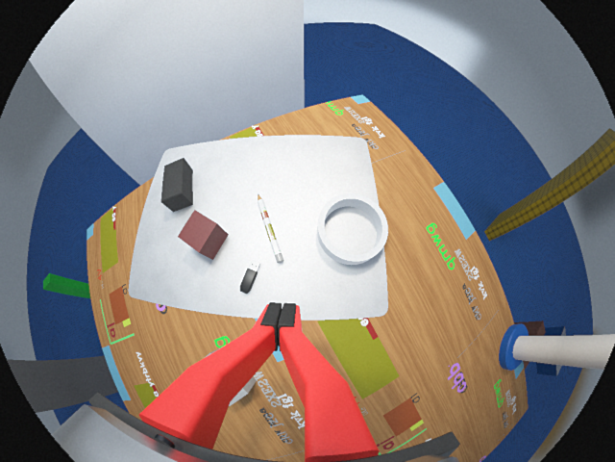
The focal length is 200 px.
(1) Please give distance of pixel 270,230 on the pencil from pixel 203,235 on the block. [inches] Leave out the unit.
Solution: 3.4
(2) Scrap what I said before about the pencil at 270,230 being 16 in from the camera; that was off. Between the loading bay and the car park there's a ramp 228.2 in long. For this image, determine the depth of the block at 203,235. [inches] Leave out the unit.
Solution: 8.9
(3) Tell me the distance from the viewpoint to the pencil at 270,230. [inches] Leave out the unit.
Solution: 10.3
